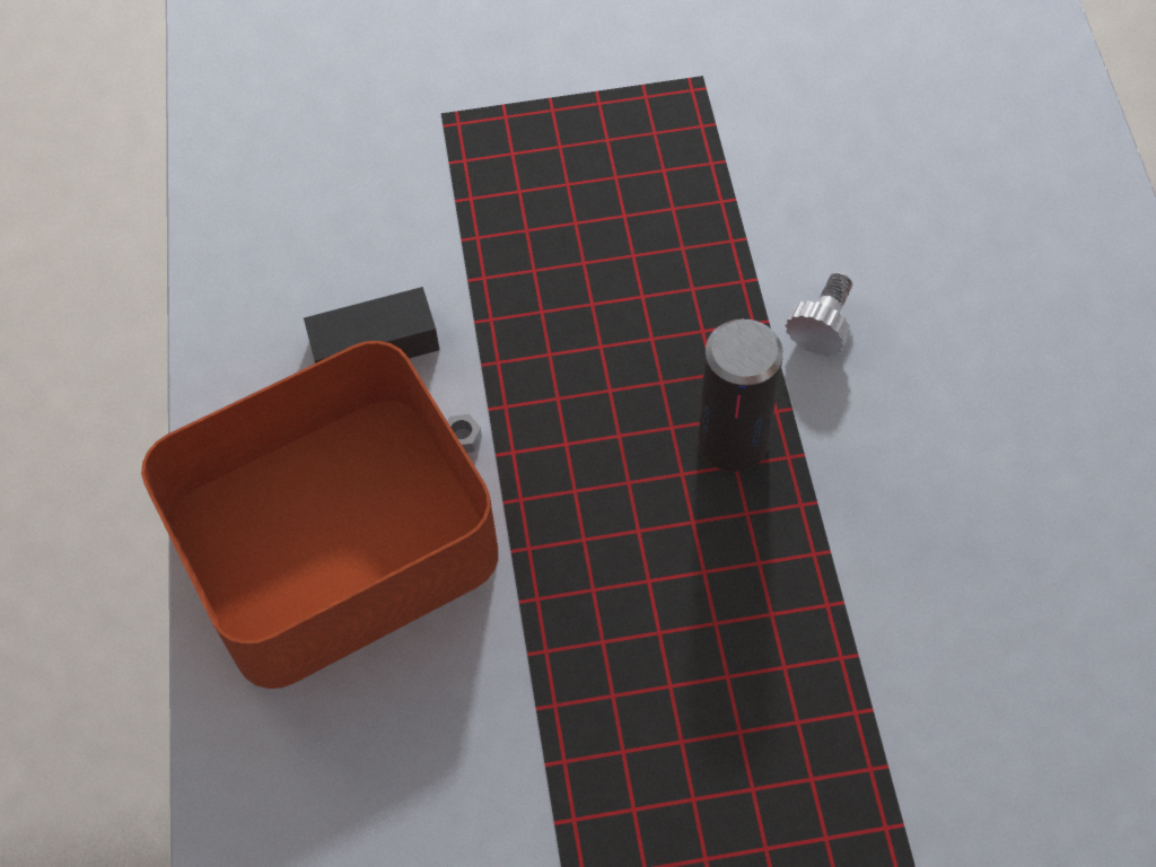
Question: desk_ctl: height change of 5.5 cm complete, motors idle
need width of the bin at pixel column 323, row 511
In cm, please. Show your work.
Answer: Depth ~ 115.0 cm
Endpoints: (190, 579), (461, 443)
Apparent size = sqrt((461 - 190)**2 + (579 - 443)**2) = 303 px
Focal length ~ 1600 px
Actual size = depth * apparent size / focal length = 115.0 * 303 / 1600 = 21.8 cm
